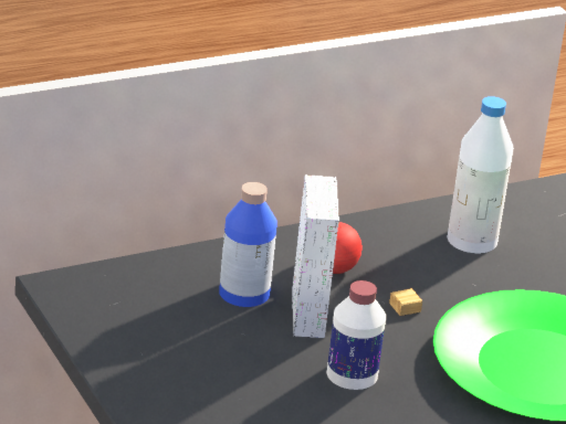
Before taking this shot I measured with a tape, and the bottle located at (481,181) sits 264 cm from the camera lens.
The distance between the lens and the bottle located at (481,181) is 264 cm.
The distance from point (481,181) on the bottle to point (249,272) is 33 cm.
